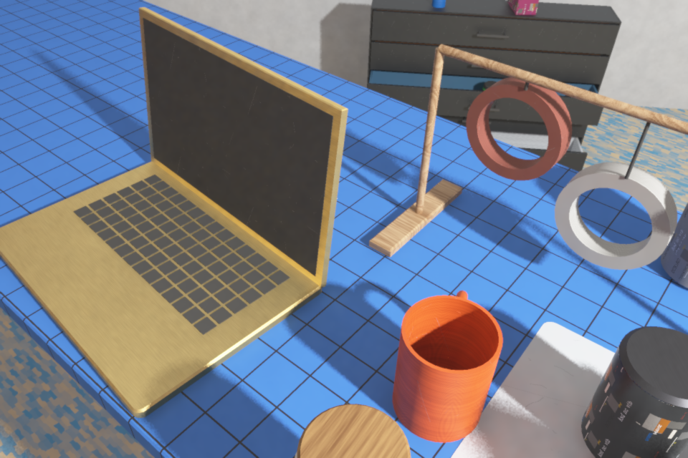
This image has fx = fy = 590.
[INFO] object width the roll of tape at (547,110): 10.4cm
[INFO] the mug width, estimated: 7.7cm
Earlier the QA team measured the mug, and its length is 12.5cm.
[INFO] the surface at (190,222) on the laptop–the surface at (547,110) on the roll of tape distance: 40.8cm
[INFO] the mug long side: 12.5cm
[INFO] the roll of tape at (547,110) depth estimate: 54.6cm
